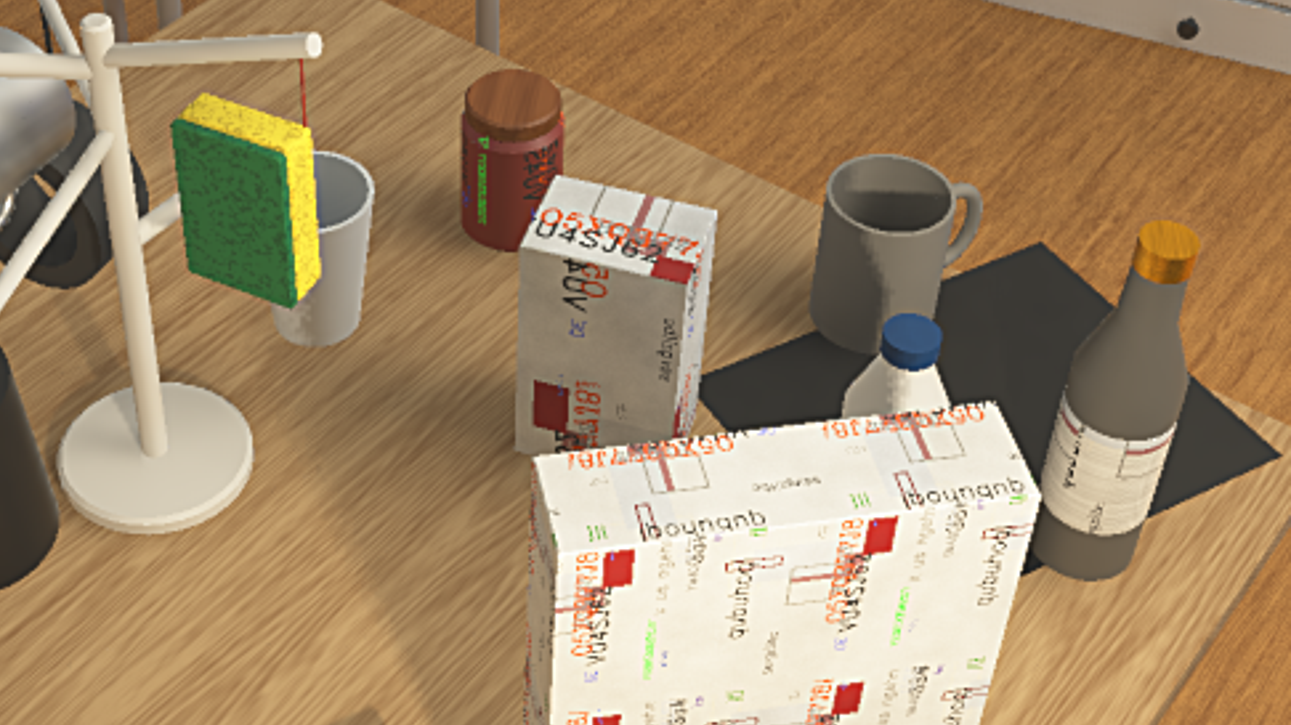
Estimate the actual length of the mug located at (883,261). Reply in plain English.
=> Roughly 12.5 centimetres.
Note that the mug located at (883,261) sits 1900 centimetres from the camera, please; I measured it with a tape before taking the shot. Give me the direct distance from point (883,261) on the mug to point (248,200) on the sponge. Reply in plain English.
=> Looks like 44.1 centimetres.
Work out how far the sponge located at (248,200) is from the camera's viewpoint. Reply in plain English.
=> It's roughly 103.6 centimetres from the lens.
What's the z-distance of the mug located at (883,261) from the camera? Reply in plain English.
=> Roughly 128.4 centimetres. The 1900 centimetres figure must have the wrong number or unit.
